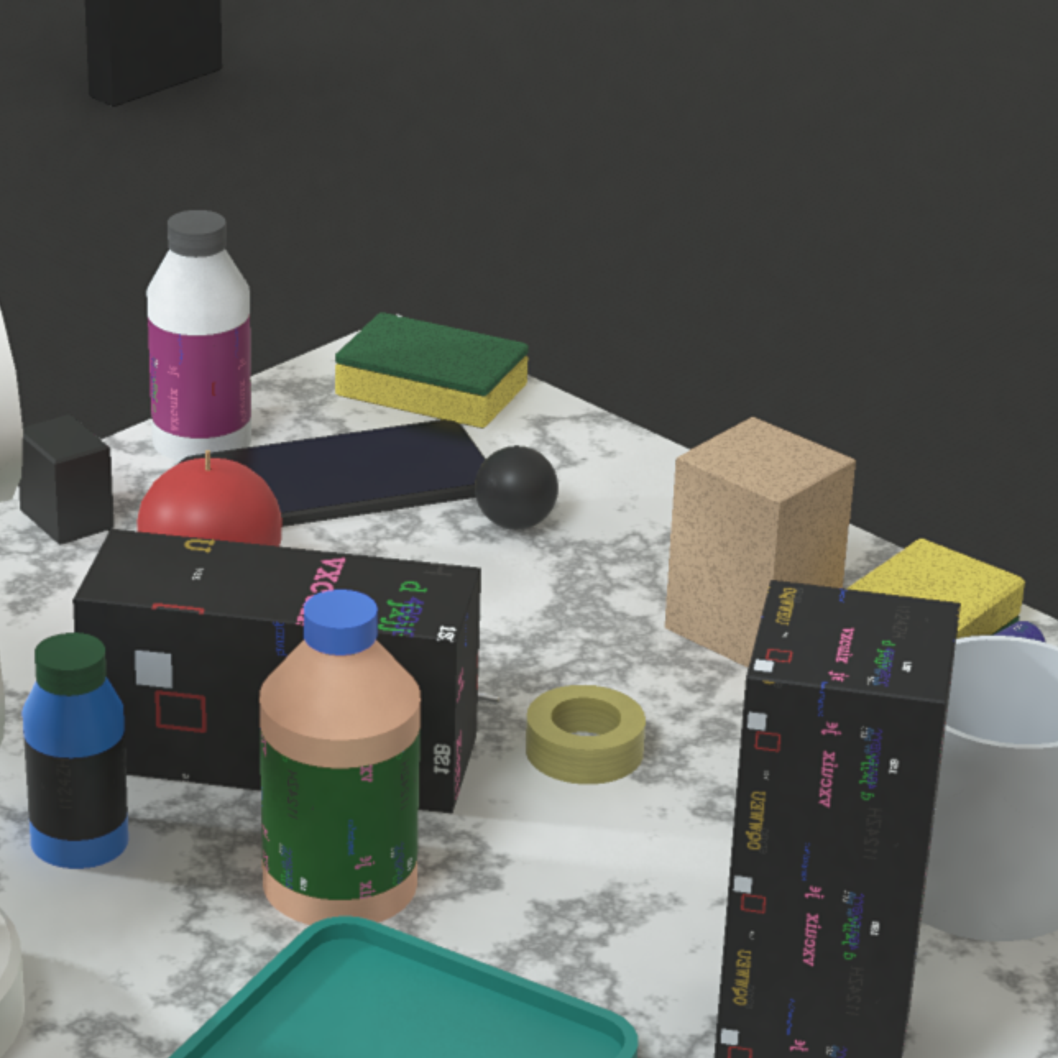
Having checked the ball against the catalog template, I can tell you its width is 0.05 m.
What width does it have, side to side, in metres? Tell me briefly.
The span of the ball from edge to edge is 0.05 m.

